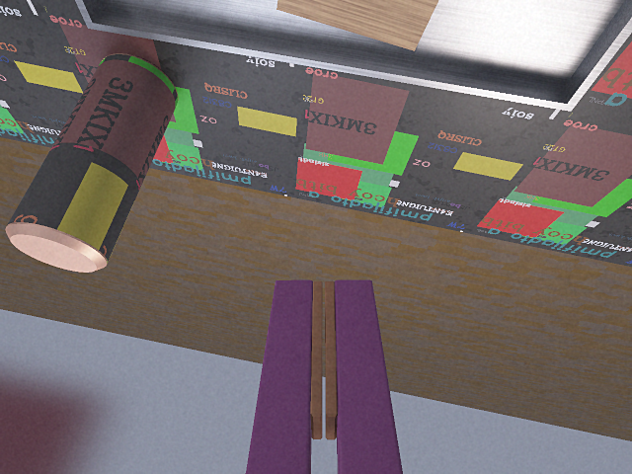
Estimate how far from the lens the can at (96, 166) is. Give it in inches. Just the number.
10

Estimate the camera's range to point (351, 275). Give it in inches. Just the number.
85.8

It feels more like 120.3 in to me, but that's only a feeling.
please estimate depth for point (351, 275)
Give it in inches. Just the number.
85.8

